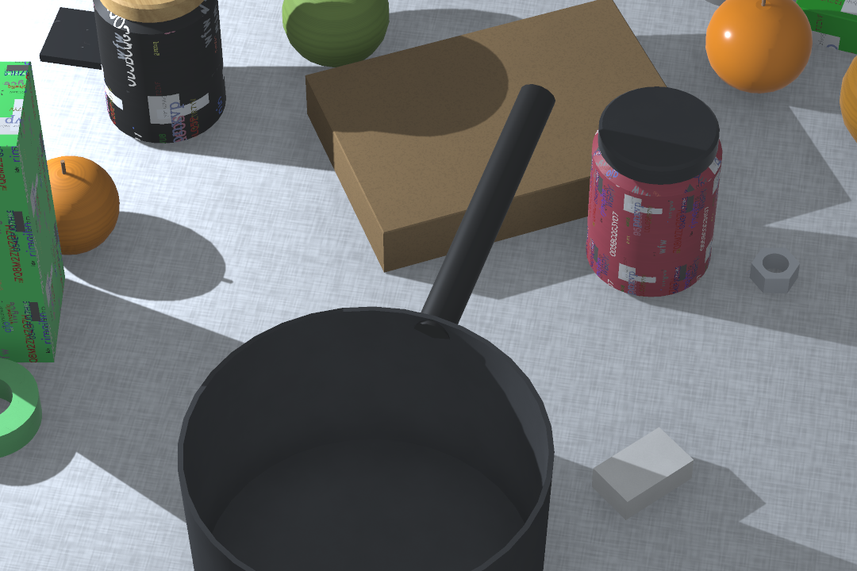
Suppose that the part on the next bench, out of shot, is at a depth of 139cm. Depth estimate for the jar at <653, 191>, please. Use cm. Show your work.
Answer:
Real size ≈ 7.6 cm
Opposite edges: (589, 187), (717, 195)
Size in pixels = √((717 - 589)² + (195 - 187)²) = 128 px
Focal length ≈ 2620 px
Distance = focal length · real size / size in pixels = 2620 · 7.6 / 128 = 155.6 cm
